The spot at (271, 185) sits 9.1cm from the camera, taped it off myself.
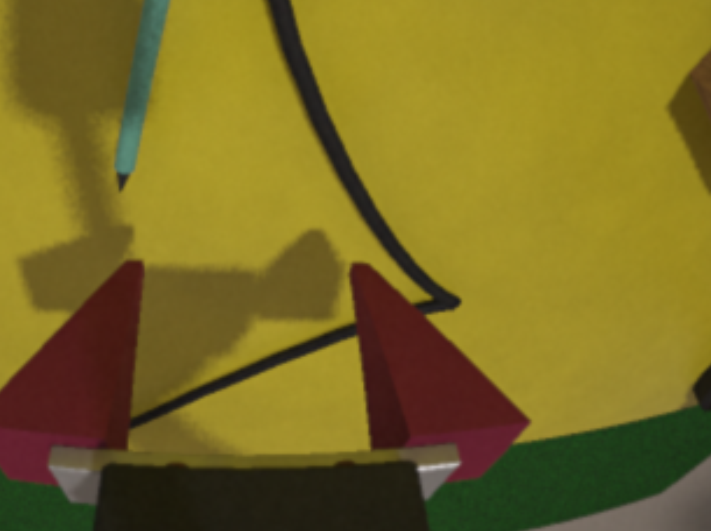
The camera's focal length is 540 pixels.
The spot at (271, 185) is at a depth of 9.1cm.
